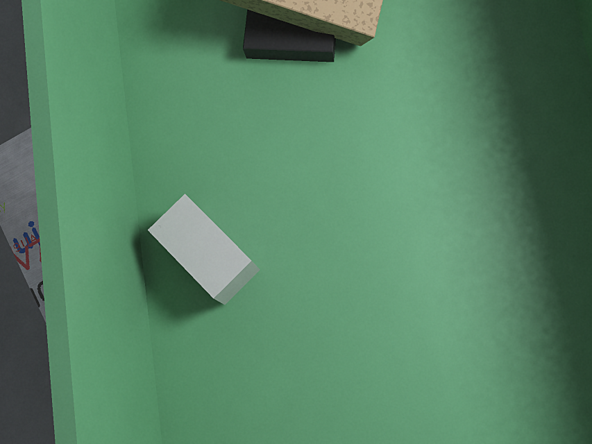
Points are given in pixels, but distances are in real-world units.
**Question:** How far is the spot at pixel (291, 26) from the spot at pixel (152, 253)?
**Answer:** ~214 mm.

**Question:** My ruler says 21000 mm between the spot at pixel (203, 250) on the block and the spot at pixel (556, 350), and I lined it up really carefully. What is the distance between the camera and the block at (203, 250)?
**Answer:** ~558 mm.

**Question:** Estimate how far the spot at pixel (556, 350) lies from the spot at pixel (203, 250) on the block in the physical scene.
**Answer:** About 269 mm, going by the photo. Is 21000 mm a typo?

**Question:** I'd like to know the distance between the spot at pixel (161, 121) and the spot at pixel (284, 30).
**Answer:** ~125 mm.

